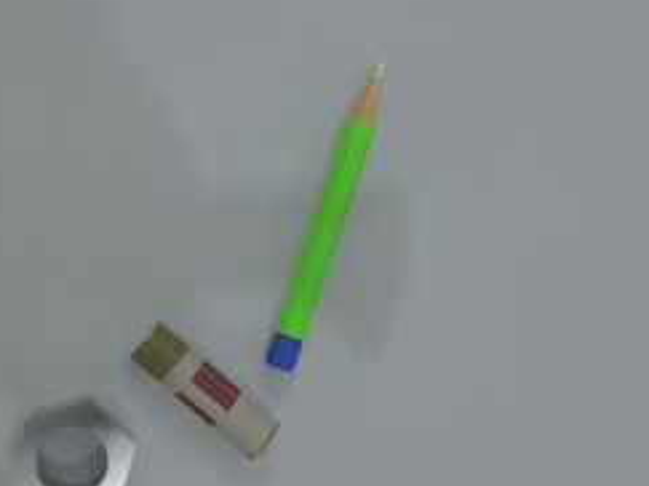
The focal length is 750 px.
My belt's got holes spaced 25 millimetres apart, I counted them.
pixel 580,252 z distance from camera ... 274 millimetres
